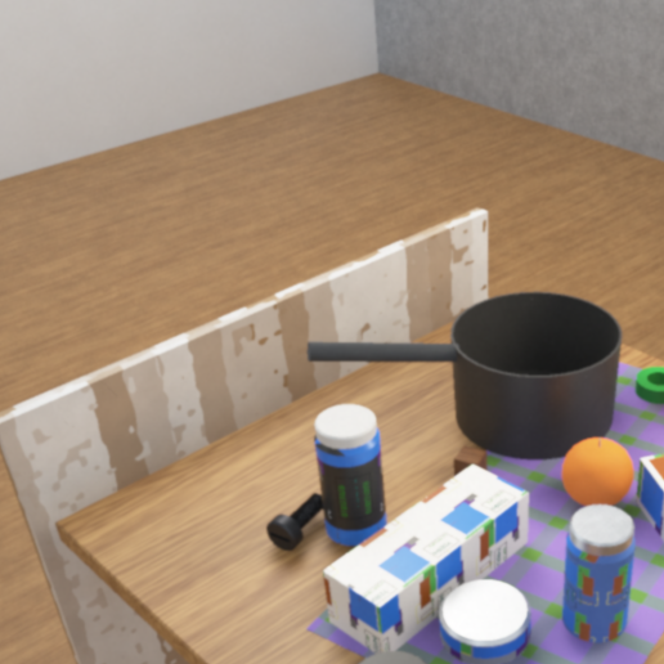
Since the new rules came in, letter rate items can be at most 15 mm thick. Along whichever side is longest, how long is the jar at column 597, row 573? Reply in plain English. Along its longest axis, the jar at column 597, row 573 measures 131 mm.
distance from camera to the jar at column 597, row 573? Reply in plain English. The jar at column 597, row 573 has a depth from the camera of 899 mm.
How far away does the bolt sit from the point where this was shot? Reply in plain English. Measured from the camera, the bolt is 1056 mm away.
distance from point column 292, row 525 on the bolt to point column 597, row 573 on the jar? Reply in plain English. Straight-line distance, point column 292, row 525 on the bolt to point column 597, row 573 on the jar: 332 mm.
